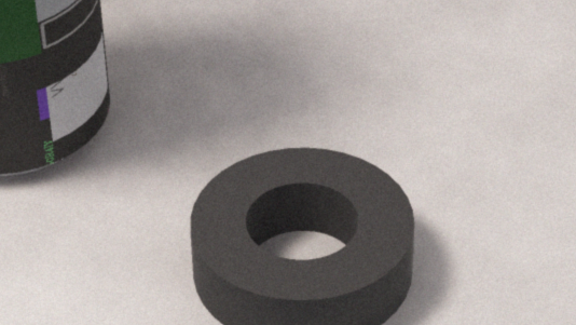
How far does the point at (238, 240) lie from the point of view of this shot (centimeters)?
52.5cm
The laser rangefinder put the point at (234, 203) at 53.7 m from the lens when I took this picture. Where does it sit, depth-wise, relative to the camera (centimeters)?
53.7 m can't be right. It looks like about 53.7cm.
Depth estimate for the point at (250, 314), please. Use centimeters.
51.6cm
